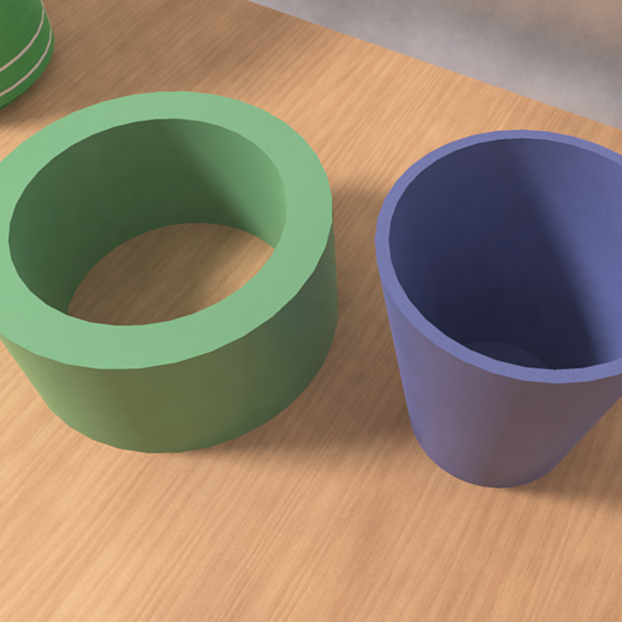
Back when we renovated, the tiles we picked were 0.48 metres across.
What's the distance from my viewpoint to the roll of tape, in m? It's about 0.26 metres away.
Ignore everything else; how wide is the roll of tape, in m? Somewhere near 0.099 metres.
